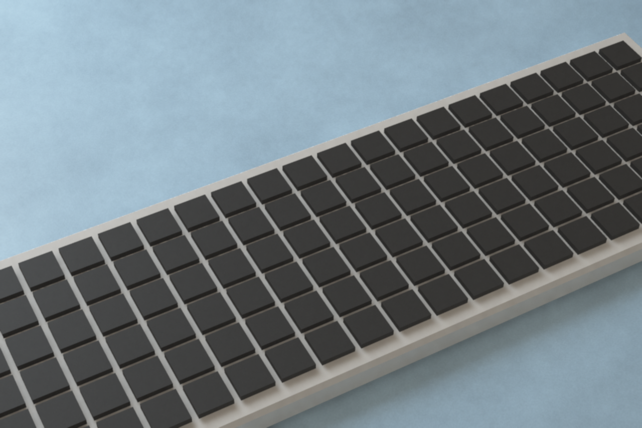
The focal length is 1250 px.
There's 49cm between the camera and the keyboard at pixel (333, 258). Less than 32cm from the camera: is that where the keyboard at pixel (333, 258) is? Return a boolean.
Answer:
false
